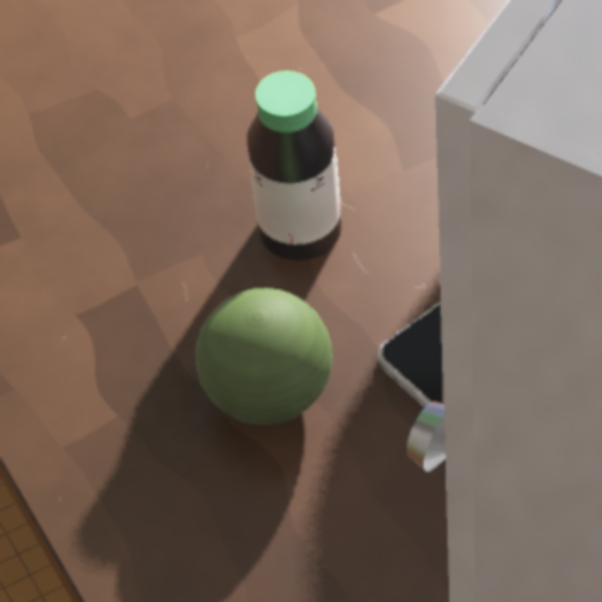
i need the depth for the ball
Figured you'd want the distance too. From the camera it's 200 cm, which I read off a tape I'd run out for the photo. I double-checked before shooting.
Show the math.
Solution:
Depth ≈ 200.0 cm (your figure)
Answer: 200.0 cm
